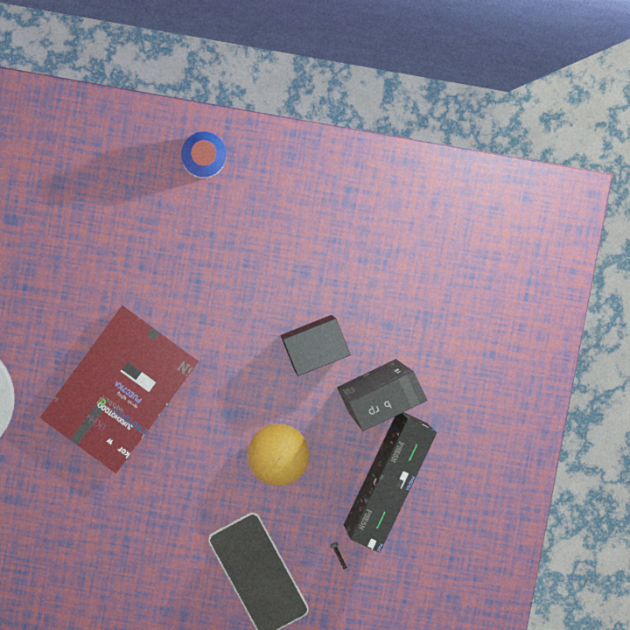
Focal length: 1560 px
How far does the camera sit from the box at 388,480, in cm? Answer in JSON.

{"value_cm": 192}

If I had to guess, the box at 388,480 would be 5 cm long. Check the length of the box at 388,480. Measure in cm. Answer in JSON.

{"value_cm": 17}

